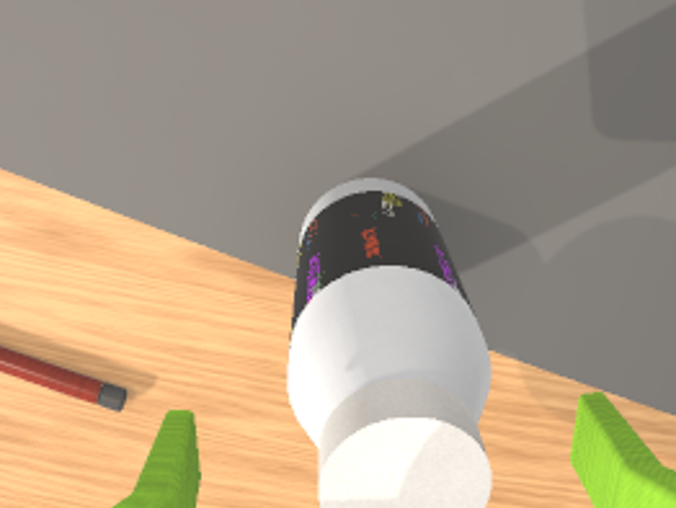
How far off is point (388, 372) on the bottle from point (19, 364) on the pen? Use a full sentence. Taking depth into account, point (19, 364) on the pen and point (388, 372) on the bottle are 16.3 centimetres apart.
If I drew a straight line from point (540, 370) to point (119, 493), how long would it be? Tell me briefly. Point (540, 370) and point (119, 493) are 16 centimetres apart.
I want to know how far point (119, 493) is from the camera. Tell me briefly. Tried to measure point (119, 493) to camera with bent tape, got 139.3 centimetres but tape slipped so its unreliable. The range from the camera to point (119, 493) is 28.3 centimetres.
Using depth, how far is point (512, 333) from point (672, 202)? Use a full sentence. The vector from point (512, 333) to point (672, 202) has a length of 6.9 centimetres.
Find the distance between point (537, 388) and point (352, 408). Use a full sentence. Measured point to point, point (537, 388) and point (352, 408) are 15.1 centimetres apart.
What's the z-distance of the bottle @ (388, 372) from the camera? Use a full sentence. Relative to the camera, the bottle @ (388, 372) sits at a depth of 14.3 centimetres.
